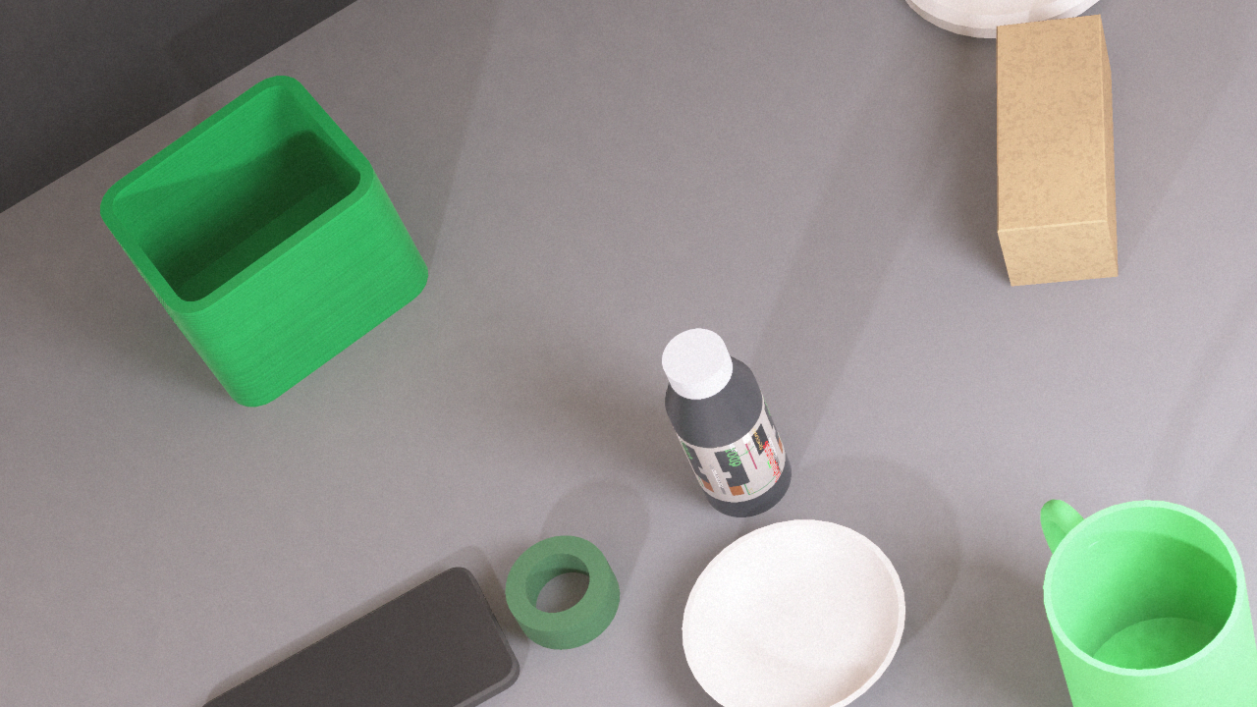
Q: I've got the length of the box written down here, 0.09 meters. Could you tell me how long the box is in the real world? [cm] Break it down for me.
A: Actual size ~ 9.0 cm (given)
There's nothing to calculate: the length is 9.0 cm.
